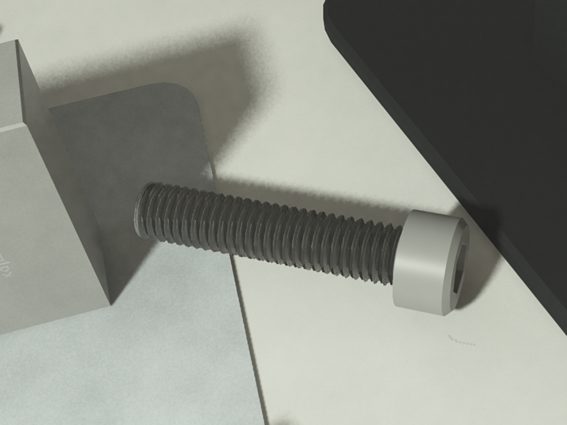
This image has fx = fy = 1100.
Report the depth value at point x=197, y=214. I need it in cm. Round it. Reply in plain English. The depth at point x=197, y=214 is 35 centimeters.
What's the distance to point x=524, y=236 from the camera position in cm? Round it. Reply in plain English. Relative to the camera, point x=524, y=236 sits at a depth of 35 centimeters.
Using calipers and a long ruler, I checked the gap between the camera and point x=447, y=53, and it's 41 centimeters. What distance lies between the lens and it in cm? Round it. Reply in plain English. Seen from the camera, point x=447, y=53 lies at a depth of 41 centimeters.
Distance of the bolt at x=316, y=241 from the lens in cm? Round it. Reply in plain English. Measured from the camera, the bolt at x=316, y=241 is 35 centimeters away.
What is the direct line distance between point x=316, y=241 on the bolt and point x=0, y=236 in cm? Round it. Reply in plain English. The 3D distance between point x=316, y=241 on the bolt and point x=0, y=236 comes to 10 centimeters.
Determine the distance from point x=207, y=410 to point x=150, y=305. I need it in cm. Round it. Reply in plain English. The distance from point x=207, y=410 to point x=150, y=305 is 5 centimeters.
